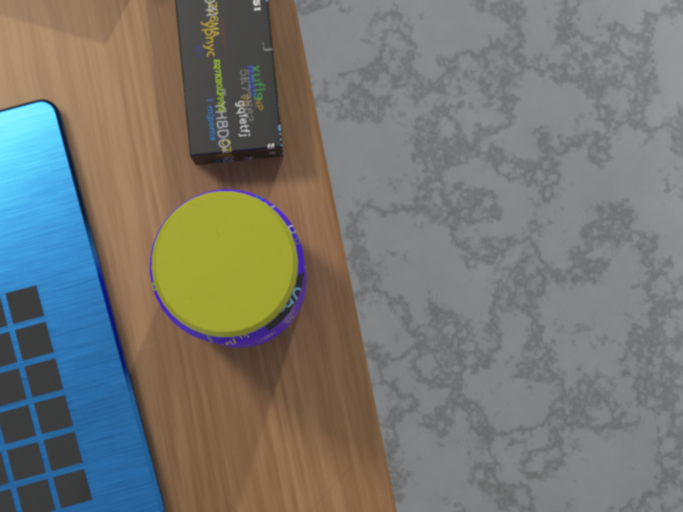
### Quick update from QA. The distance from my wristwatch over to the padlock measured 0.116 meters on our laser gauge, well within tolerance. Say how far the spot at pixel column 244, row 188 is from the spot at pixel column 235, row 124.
0.046 meters

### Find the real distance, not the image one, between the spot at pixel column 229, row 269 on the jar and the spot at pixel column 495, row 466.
0.986 meters

